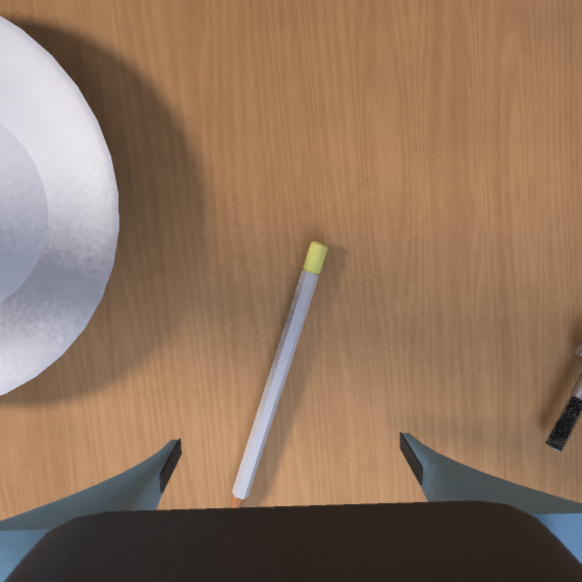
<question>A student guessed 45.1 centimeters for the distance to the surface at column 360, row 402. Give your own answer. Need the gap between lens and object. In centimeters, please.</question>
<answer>The depth is 20.6 centimeters.</answer>
